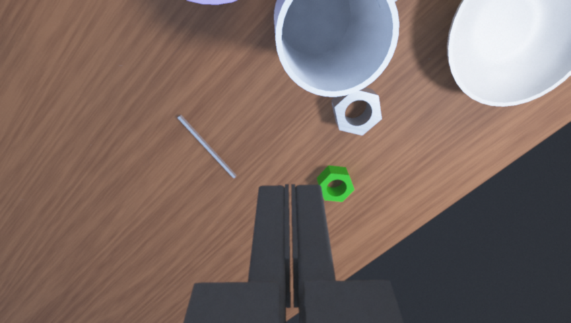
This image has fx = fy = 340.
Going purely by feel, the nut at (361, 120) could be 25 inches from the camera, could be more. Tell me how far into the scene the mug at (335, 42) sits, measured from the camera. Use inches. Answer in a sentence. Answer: The z-distance from the camera to the mug at (335, 42) is 11 inches.
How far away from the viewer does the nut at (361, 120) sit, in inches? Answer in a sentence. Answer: The depth of the nut at (361, 120) is 12 inches.
